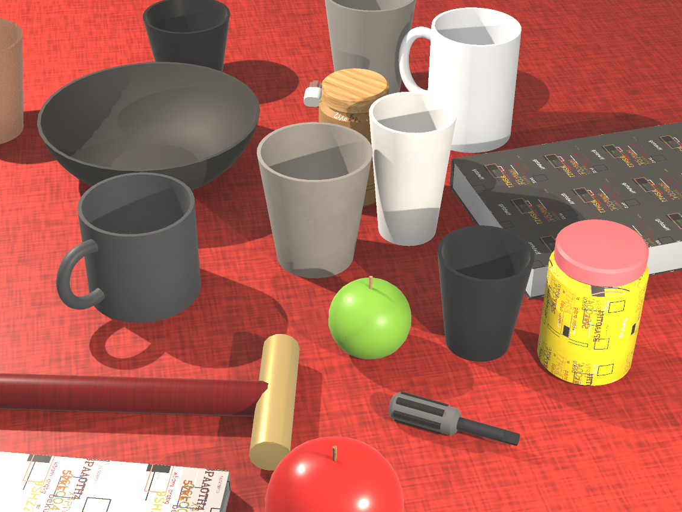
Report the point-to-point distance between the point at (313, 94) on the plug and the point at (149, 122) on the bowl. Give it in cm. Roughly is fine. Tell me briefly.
Roughly 17 cm.
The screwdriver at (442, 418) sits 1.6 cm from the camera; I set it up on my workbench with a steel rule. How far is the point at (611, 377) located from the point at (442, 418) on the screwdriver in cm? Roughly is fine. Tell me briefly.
Somewhere around 13 cm.
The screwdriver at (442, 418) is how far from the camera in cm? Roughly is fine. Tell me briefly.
1.6 cm can't be right. It looks like about 83 cm.
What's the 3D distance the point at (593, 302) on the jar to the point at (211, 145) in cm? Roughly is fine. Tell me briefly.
Roughly 44 cm in a straight line.
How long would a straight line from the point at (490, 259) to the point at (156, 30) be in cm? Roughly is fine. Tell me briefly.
Around 45 cm, point to point.
